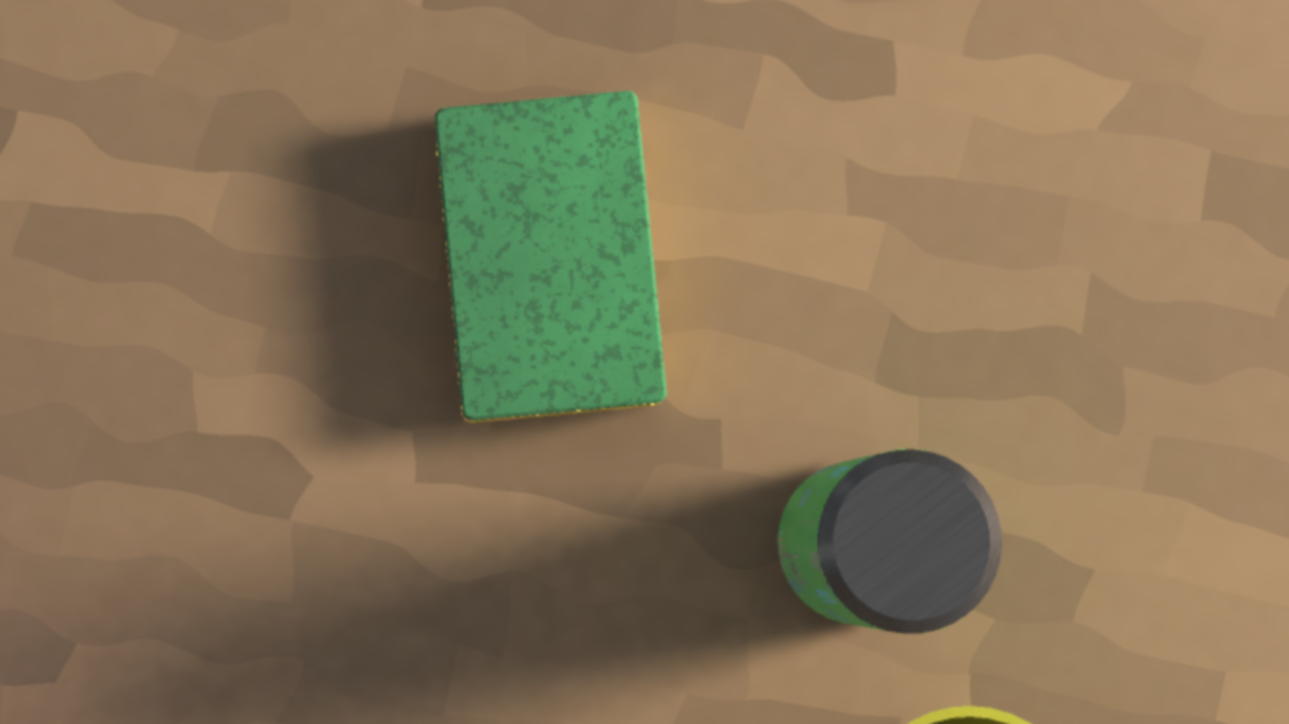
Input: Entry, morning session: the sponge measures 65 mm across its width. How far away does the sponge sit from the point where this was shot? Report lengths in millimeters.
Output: 1125 mm.
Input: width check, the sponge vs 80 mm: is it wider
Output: No.
